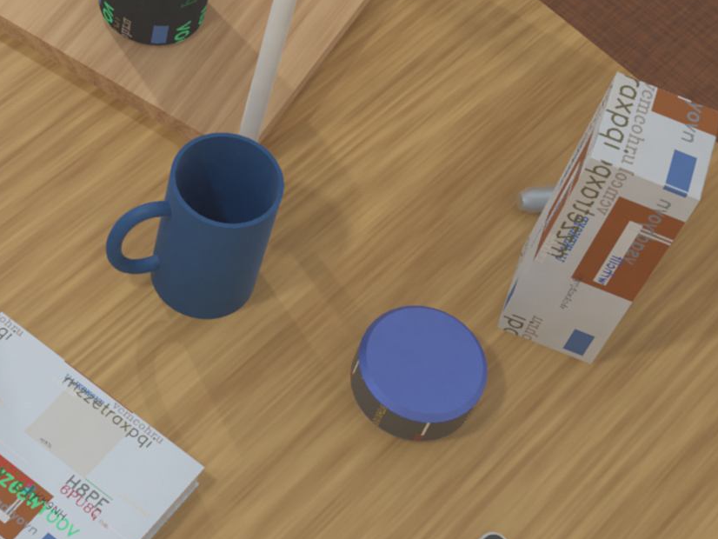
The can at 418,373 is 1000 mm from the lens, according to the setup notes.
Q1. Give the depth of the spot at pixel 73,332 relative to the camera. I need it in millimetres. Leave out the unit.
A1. 1003

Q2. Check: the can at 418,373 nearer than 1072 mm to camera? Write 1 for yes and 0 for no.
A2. 1

